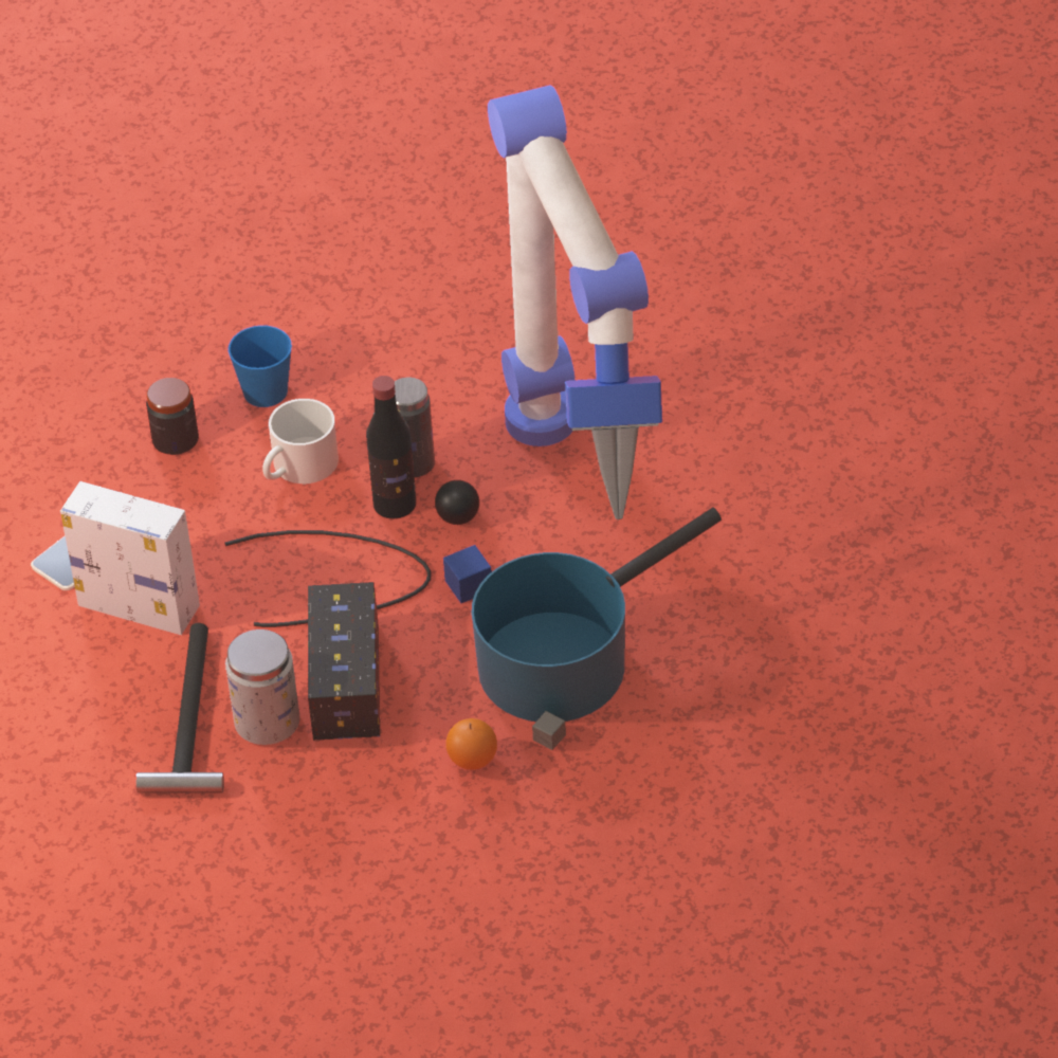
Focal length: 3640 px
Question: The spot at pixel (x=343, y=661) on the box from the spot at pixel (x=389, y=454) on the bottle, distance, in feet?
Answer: 1.1

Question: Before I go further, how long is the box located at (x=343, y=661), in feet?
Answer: 0.7

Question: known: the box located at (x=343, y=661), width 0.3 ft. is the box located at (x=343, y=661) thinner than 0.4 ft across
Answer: Yes.

